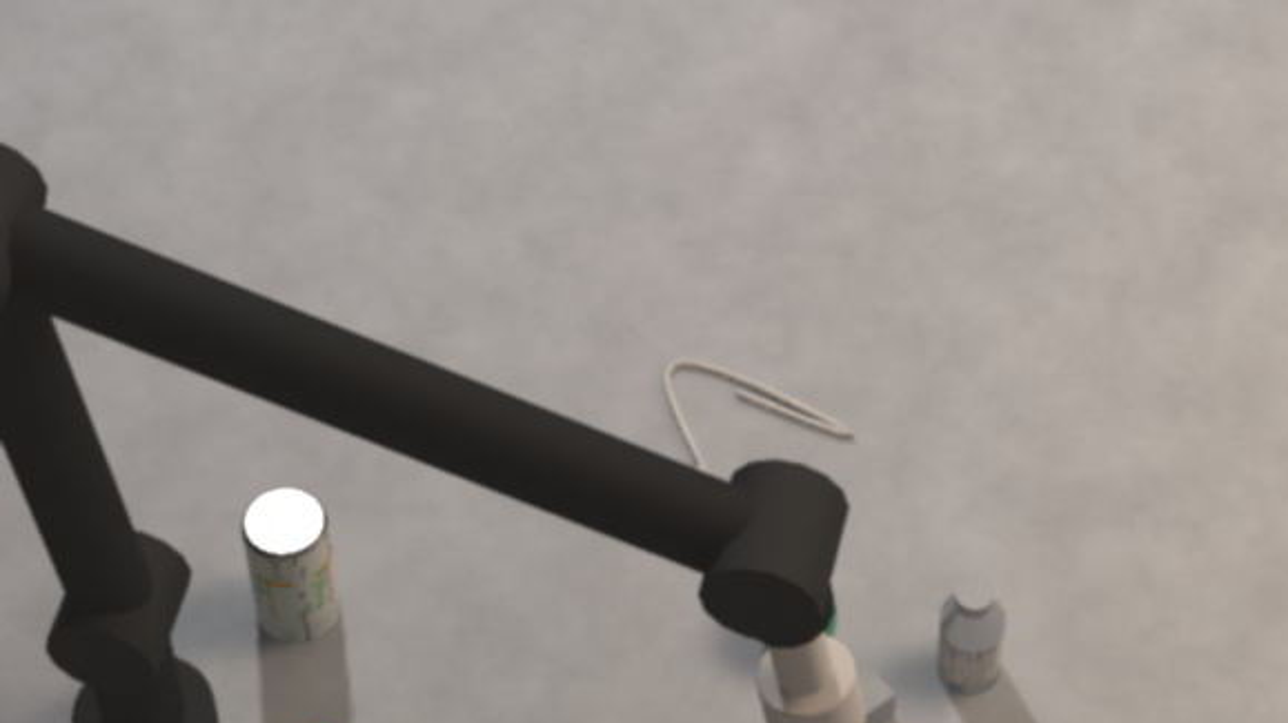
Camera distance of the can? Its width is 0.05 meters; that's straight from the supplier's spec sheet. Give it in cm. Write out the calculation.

True size ≈ 5.0 cm (as stated)
Endpoints: (249, 573), (332, 558)
Apparent size = sqrt((332 - 249)^2 + (573 - 558)^2) = 84 px
Focal length ≈ 3950 px
Distance from the camera = focal length * true size / apparent size = 3950 * 5.0 / 84 = 235.1 cm
